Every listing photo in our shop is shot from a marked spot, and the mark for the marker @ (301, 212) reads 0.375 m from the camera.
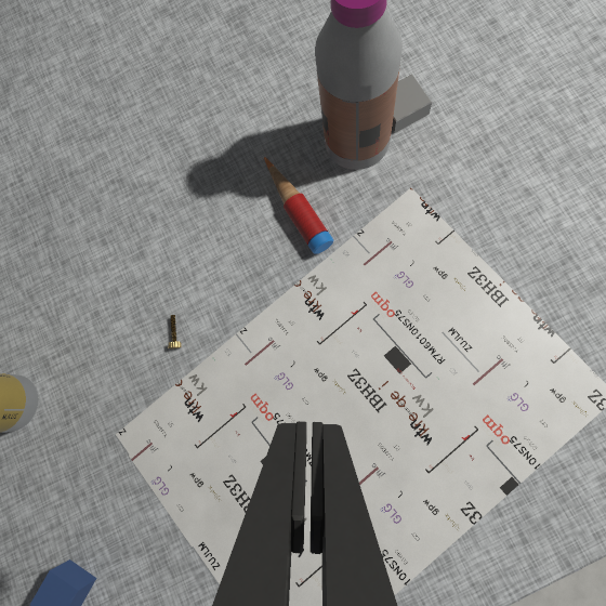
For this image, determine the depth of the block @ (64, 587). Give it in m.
About 0.332 m
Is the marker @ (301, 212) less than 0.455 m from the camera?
Yes
